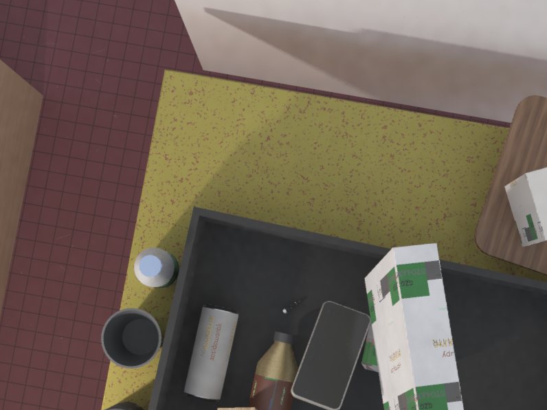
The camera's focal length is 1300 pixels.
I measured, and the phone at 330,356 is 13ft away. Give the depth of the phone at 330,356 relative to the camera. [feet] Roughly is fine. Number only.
13
